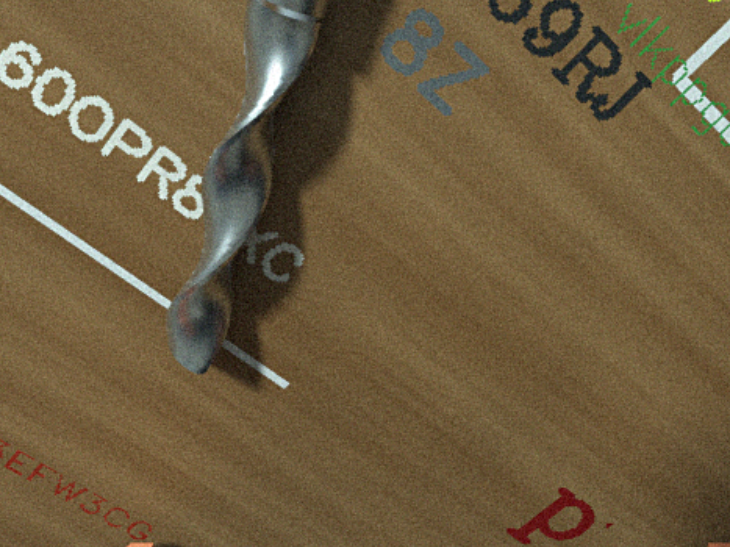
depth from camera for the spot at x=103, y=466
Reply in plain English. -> 13.4 centimetres or so.
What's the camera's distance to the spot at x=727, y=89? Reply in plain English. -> Estimated at 9.7 centimetres.
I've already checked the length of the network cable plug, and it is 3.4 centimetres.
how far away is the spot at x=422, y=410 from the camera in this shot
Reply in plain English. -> I'd say 12.5 centimetres.
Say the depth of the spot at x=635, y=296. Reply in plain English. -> 11.2 centimetres or so.
